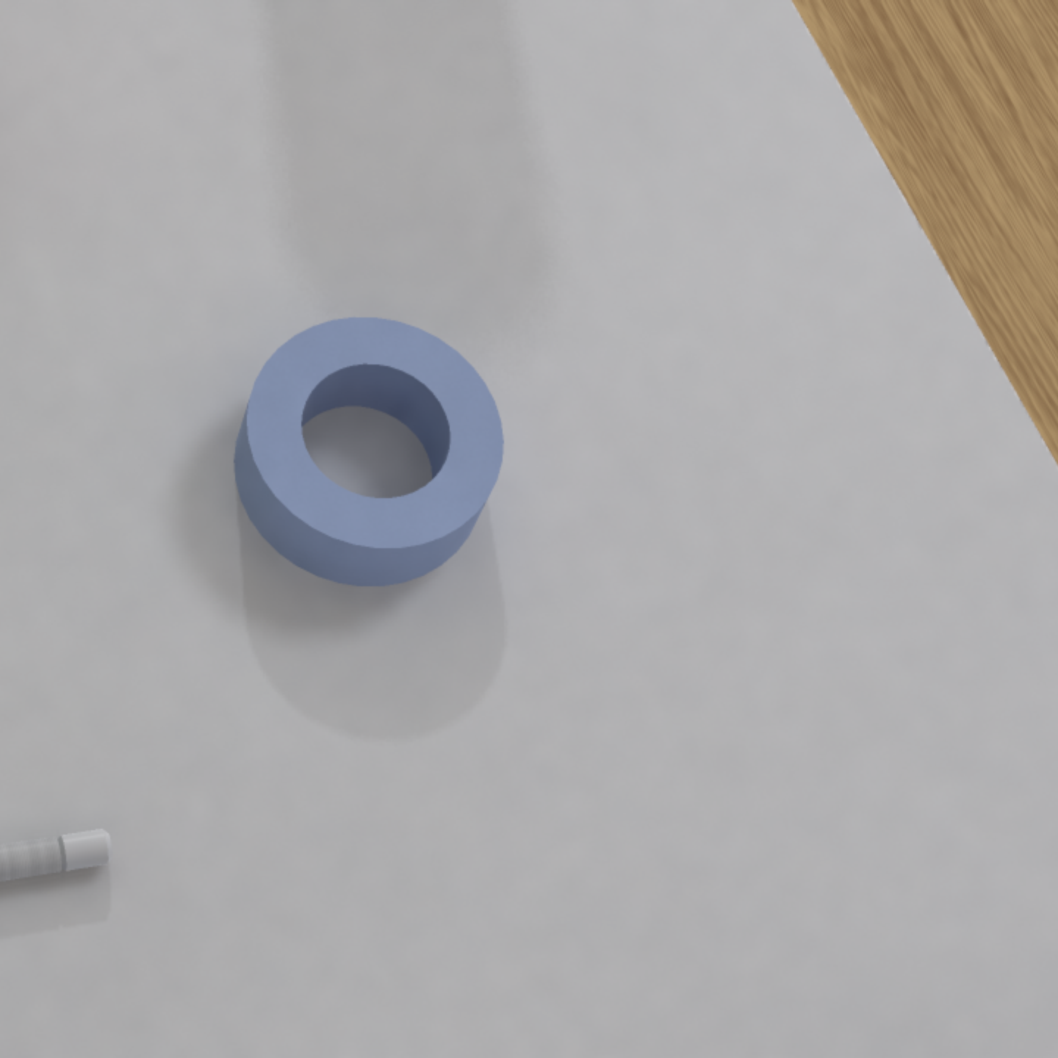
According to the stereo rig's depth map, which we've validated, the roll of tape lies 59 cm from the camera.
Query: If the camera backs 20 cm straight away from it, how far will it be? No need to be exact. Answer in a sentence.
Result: It works out to 79 cm.
